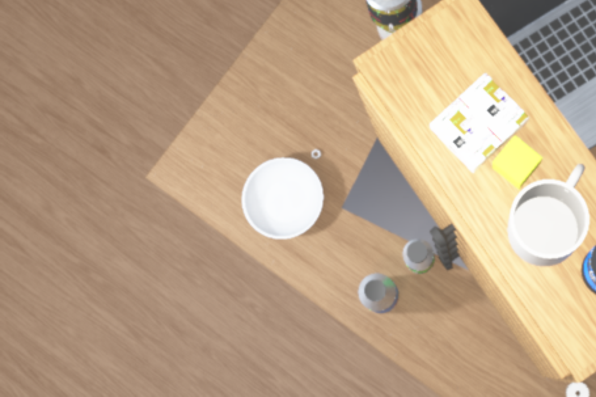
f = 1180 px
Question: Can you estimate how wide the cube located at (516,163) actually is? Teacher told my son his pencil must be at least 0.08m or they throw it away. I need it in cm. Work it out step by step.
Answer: Distance ≈ 134.3 cm
Edge pixels: (503, 151), (530, 173)
Size in pixels = √((530 - 503)² + (173 - 151)²) = 35 px
Physical size = distance × size in pixels / focal length = 134.3 × 35 / 1180 = 4.0 cm
